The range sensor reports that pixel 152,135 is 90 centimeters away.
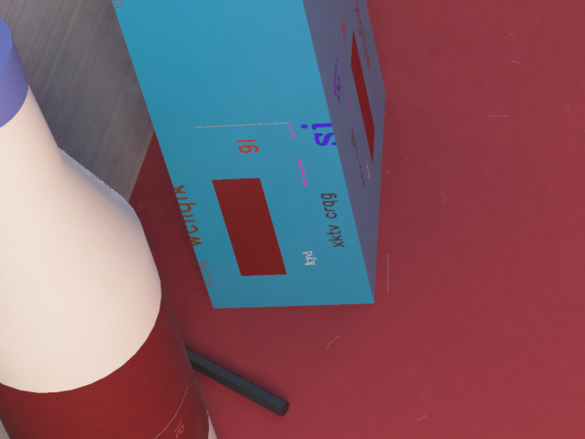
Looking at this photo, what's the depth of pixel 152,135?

90 centimeters

